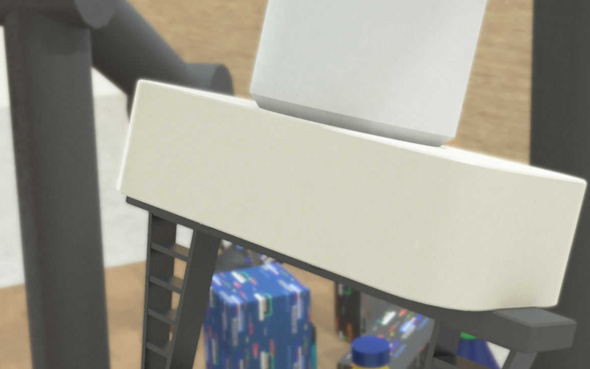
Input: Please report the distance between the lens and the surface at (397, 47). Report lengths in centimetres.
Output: 21
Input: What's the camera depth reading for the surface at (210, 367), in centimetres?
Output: 89.5
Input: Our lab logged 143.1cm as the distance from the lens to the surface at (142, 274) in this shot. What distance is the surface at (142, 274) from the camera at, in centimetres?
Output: 143.1
